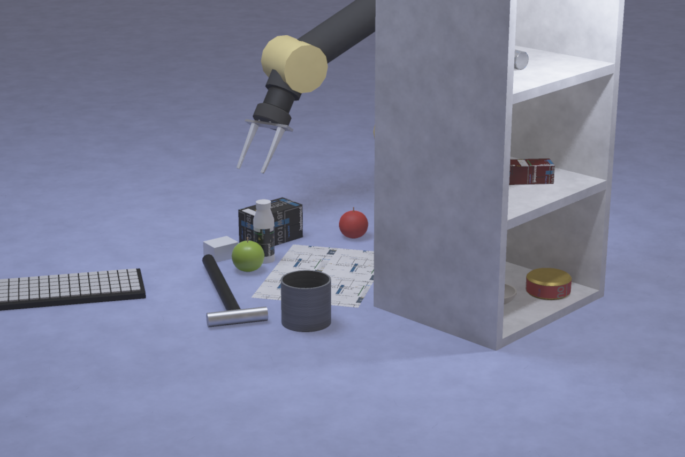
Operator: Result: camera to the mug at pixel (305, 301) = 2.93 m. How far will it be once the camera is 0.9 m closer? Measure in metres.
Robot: 2.03 m
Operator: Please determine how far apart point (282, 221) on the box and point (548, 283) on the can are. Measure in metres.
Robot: About 0.74 m
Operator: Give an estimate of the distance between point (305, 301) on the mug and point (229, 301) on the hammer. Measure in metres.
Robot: About 0.21 m
